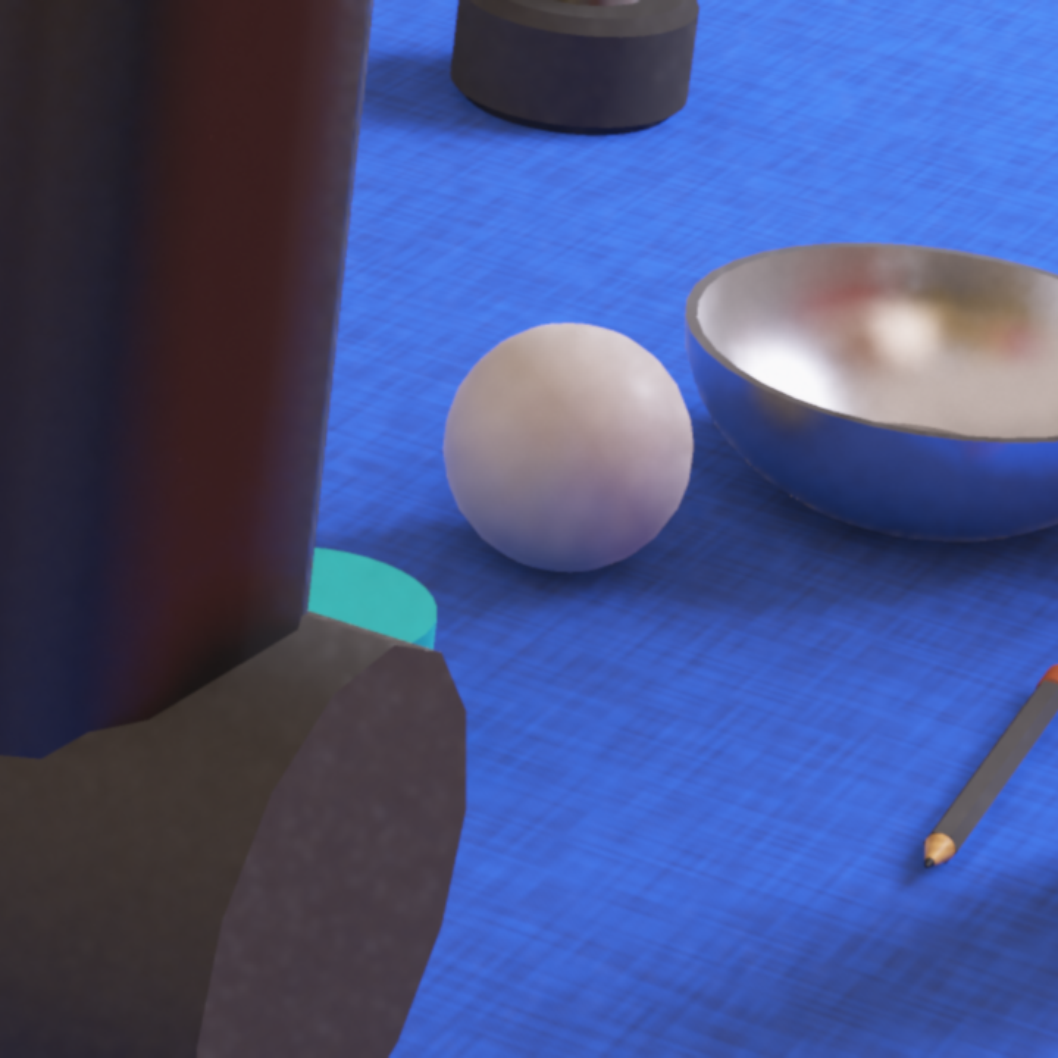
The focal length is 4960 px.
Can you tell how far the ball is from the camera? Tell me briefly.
1.106 m or so.
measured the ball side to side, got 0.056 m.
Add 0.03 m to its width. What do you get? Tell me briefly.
It works out to 0.086 m.
